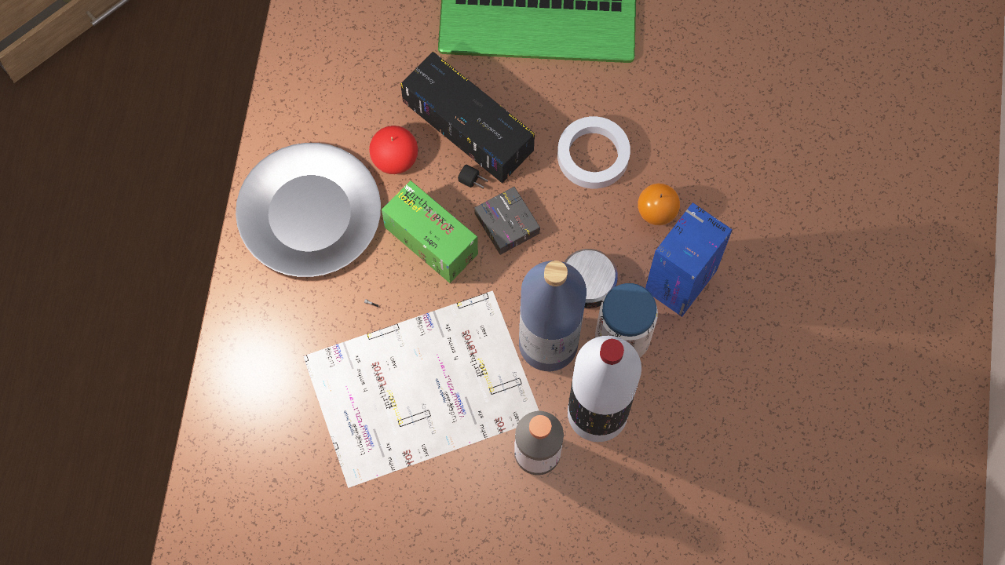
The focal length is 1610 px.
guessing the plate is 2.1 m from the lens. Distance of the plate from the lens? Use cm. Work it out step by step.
Physical span ≈ 21.7 cm
Endpoints: (236, 209), (380, 209)
Apparent span = 380 - 236 = 144 px
Depth = focal length * physical span / apparent span = 1610 * 21.7 / 144 = 242.6 cm
